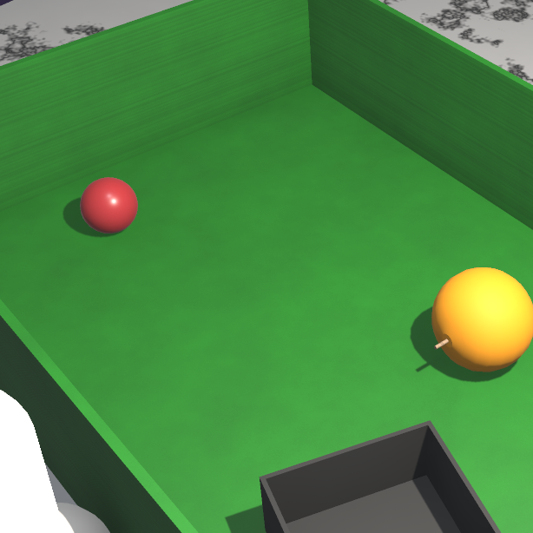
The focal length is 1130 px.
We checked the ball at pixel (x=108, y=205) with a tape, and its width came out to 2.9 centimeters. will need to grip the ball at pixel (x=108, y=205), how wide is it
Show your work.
Actual size ≈ 2.9 cm (your figure)
No estimate is needed, so the answer is 2.9 cm.
